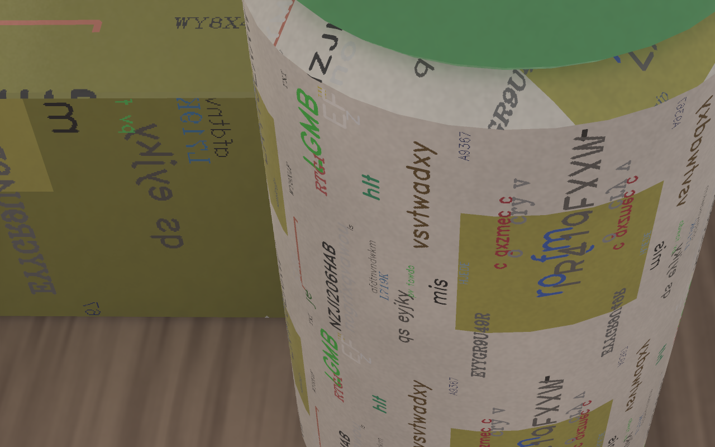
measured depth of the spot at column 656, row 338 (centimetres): 18.5
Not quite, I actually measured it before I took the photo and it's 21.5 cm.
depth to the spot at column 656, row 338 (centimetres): 21.5
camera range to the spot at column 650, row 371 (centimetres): 22.5
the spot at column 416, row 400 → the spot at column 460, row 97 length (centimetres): 7.4
